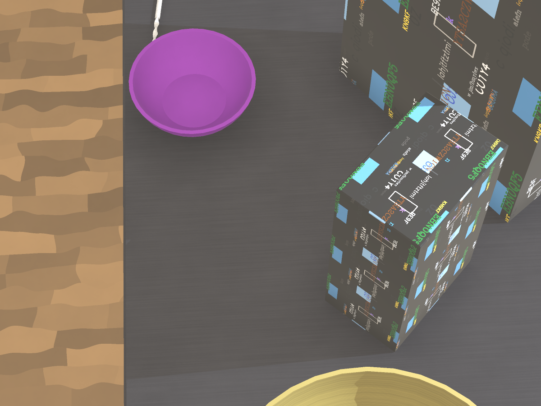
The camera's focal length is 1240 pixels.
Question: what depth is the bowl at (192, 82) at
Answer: 97.2 centimetres

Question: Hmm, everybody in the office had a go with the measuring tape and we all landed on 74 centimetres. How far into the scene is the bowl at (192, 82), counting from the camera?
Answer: 74 centimetres

